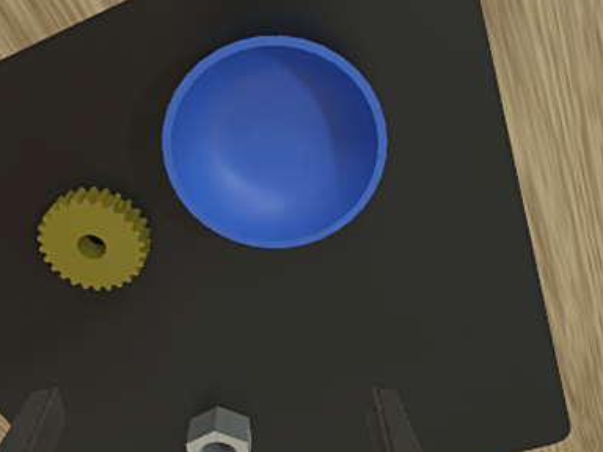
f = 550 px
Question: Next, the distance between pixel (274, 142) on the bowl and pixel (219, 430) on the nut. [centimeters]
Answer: About 15.6 cm.

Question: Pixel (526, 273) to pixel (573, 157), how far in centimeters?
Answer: It comes to 5.7 cm.

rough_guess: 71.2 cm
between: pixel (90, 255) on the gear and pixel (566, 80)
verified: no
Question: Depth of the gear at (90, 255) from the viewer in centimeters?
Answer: About 23.7 cm.

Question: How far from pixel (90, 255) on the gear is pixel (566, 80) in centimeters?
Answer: Roughly 20.5 cm.

